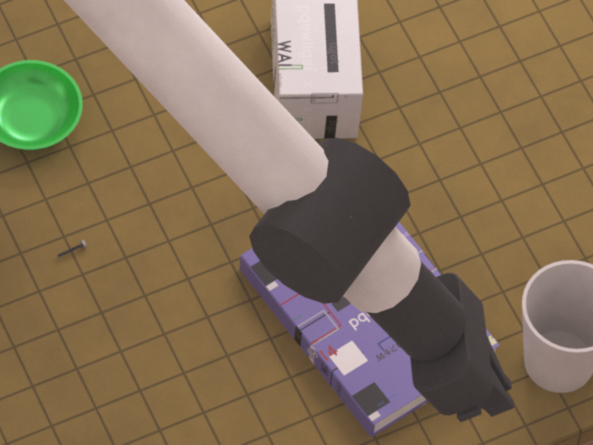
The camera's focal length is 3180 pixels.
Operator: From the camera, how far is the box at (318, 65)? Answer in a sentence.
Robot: The camera sees the box at (318, 65) at a depth of 2.68 m.
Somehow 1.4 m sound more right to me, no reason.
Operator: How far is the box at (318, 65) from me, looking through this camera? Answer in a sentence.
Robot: Seen from the camera, the box at (318, 65) lies at a depth of 2.68 m.
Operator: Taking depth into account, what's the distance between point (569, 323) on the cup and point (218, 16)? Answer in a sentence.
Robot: The vector from point (569, 323) on the cup to point (218, 16) has a length of 0.42 m.
